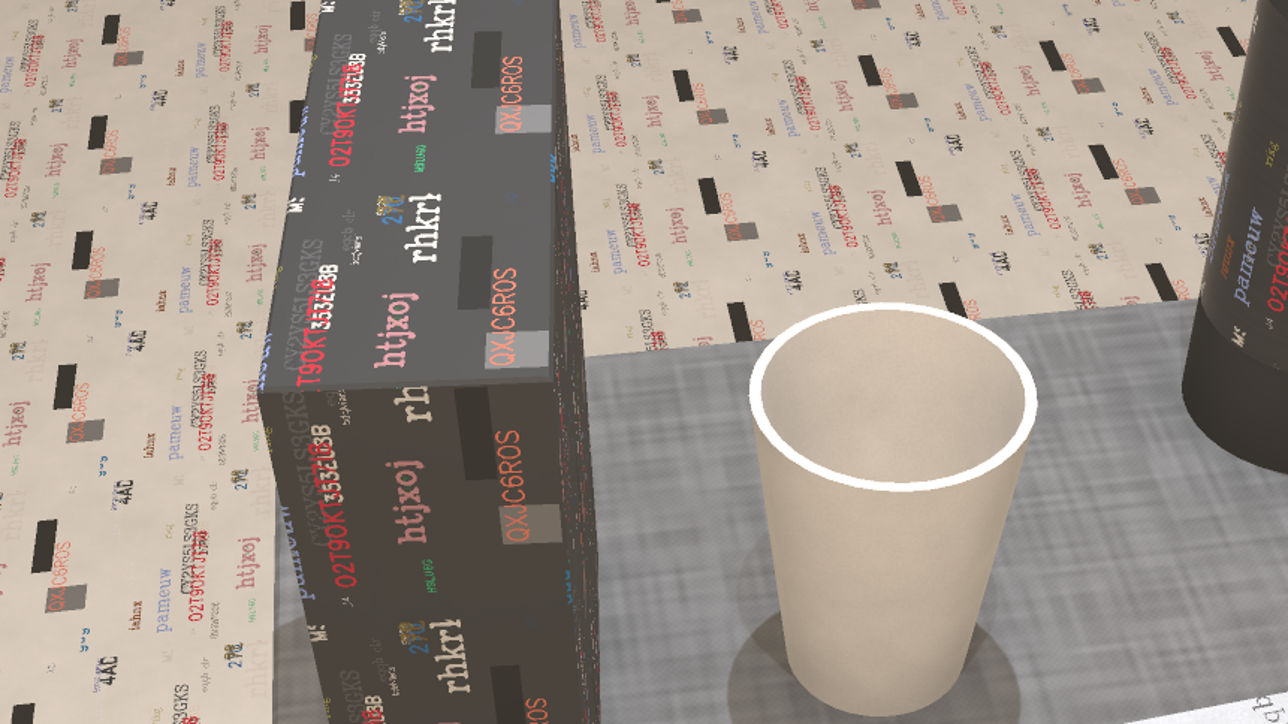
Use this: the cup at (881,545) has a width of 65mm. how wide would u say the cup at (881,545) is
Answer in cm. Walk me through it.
Real size: about 6.5 cm (your figure)
No estimate is needed, so the answer is 6.5 cm.
